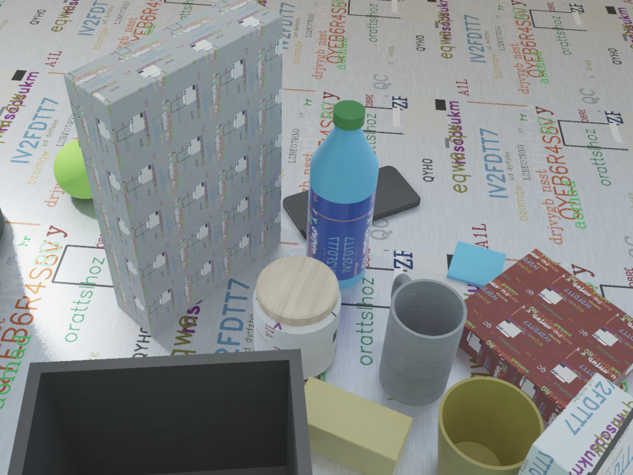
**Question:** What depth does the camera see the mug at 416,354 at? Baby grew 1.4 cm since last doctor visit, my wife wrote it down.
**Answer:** 68.2 cm.

